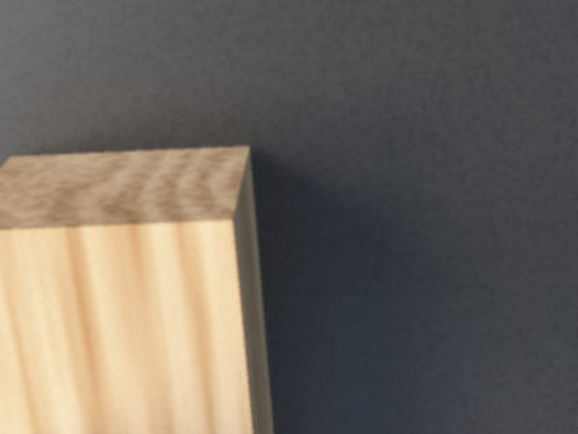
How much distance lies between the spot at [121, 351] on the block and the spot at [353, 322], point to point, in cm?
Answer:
approx 4.6 cm
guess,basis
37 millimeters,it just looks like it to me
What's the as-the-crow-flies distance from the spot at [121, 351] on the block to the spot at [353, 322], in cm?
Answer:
Around 4.6 cm.
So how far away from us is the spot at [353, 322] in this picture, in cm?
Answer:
About 16.2 cm.
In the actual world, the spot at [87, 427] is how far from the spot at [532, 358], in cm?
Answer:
I'd say 7.8 cm.
